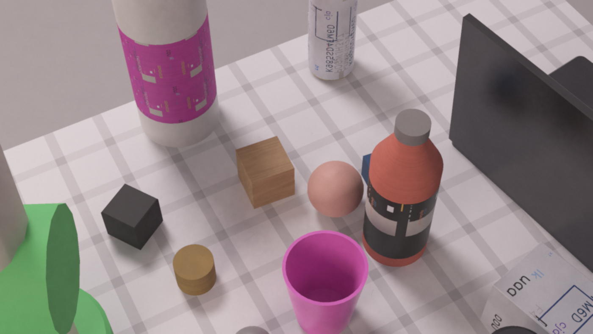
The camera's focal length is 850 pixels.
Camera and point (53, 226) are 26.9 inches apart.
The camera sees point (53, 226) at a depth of 26.9 inches.
